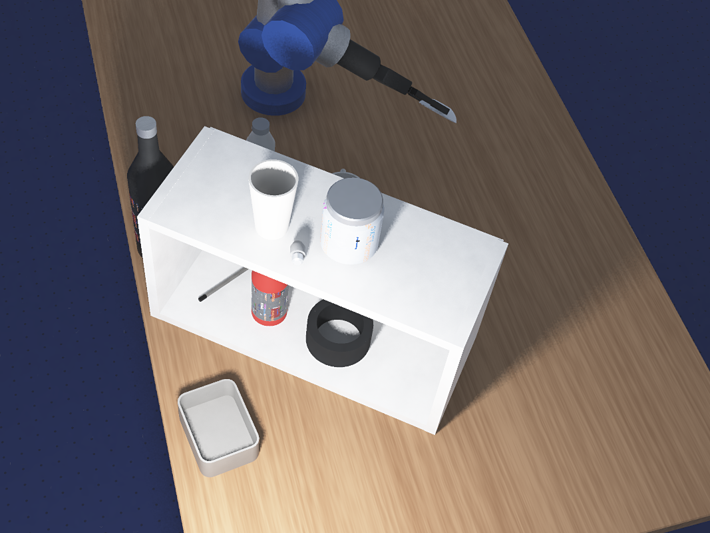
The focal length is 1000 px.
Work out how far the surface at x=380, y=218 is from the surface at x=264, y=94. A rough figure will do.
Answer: The surface at x=380, y=218 and the surface at x=264, y=94 are 2 feet apart.
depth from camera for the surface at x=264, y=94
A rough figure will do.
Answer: The range from the camera to the surface at x=264, y=94 is 6 feet.
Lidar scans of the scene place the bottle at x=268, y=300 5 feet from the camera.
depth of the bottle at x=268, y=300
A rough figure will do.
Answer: The bottle at x=268, y=300 has a depth from the camera of 5 feet.
